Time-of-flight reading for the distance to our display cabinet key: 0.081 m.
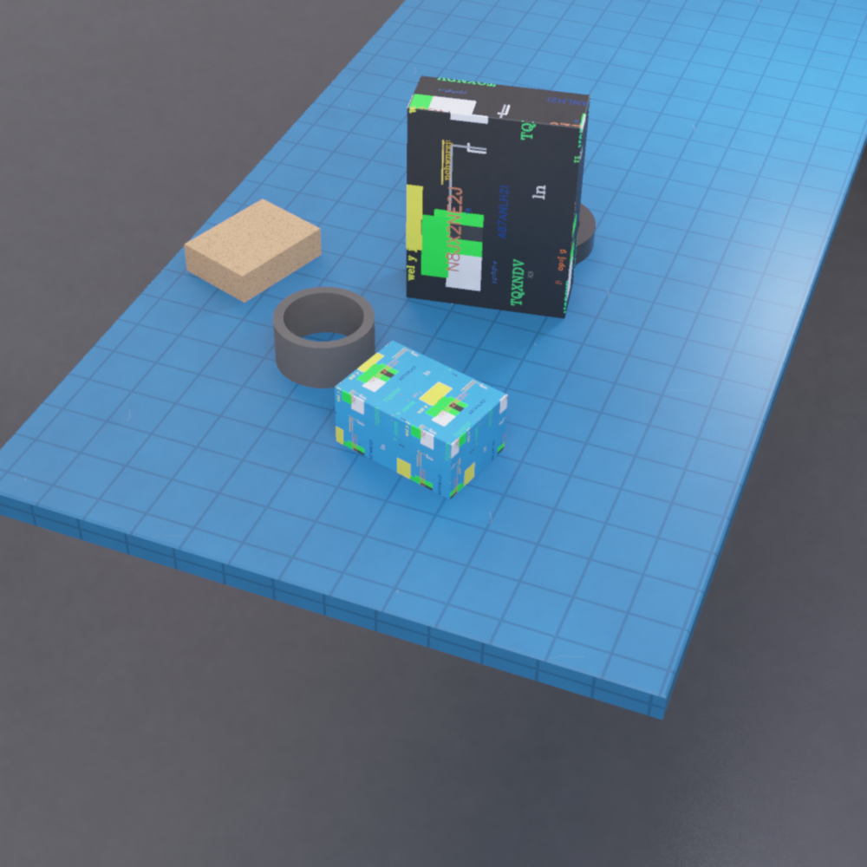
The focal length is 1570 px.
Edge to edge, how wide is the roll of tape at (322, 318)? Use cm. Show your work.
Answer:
Depth: about 145.6 cm
Opposite edges: (274, 338), (374, 336)
Span in pixels = sqrt((374 - 274)^2 + (338 - 336)^2) = 100 px
Real span = depth * span in pixels / focal length = 145.6 * 100 / 1570 = 9.3 cm
